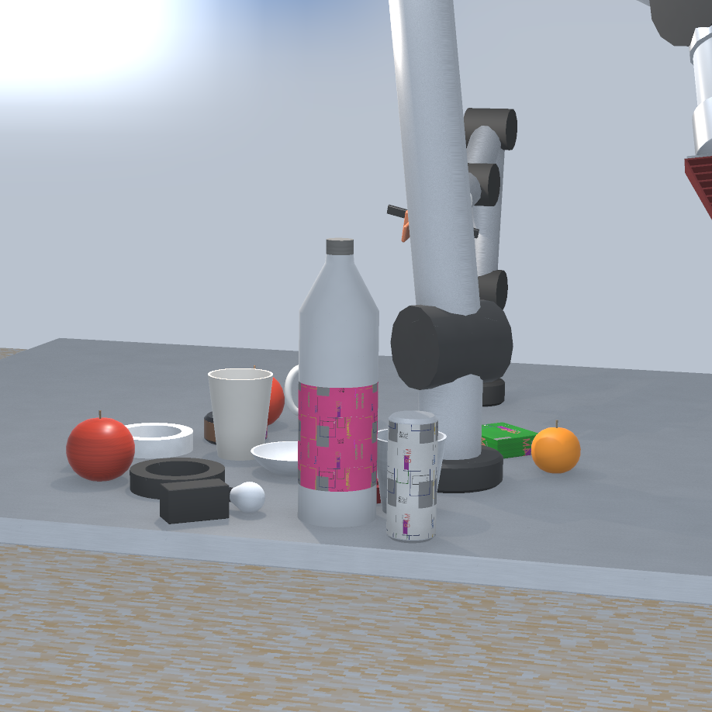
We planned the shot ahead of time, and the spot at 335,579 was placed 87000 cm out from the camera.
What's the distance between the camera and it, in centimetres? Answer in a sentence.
87000 cm can't be right. It looks like about 392 cm.
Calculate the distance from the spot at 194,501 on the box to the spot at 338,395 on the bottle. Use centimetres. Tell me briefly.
Roughly 20 cm in a straight line.
